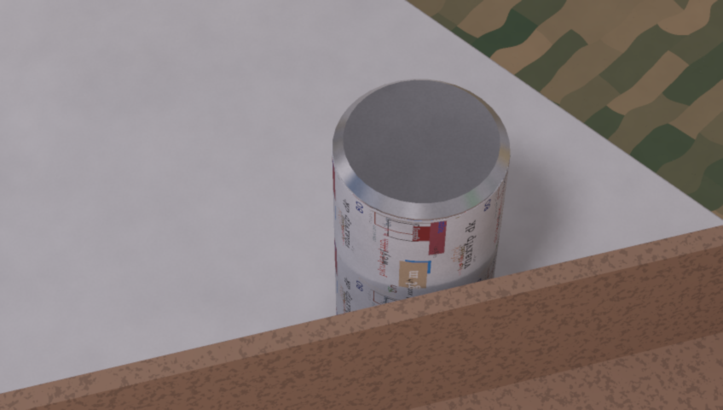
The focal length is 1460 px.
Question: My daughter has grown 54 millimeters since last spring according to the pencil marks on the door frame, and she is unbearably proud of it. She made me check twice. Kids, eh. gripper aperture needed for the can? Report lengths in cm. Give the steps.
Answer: Distance from the camera ≈ 54.3 cm
Endpoints: (334, 197), (505, 193)
Size in the image = √((505 − 334)² + (197 − 193)²) = 171 px
Real size = distance from the camera × size in the image ÷ focal length = 54.3 × 171 ÷ 1460 = 6.4 cm
